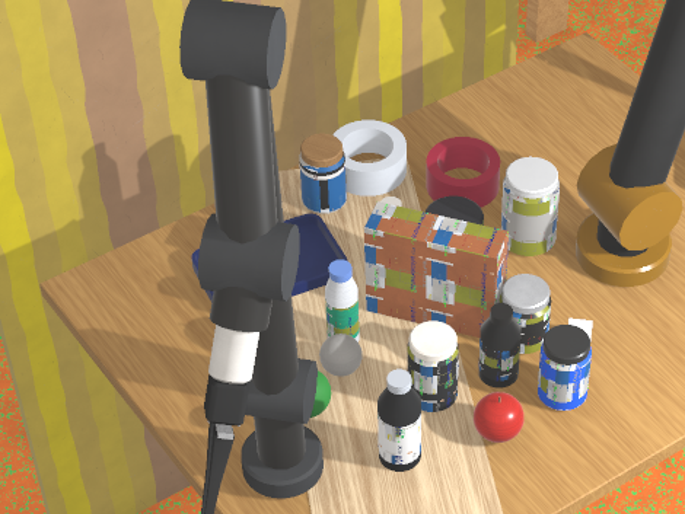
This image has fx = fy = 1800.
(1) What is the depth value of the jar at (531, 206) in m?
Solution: 2.49 m
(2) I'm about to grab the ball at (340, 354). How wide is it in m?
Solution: 0.05 m
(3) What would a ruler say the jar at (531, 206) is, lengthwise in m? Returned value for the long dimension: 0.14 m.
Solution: 0.14 m
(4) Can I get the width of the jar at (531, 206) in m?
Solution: 0.07 m
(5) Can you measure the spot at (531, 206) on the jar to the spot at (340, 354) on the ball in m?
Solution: 0.35 m
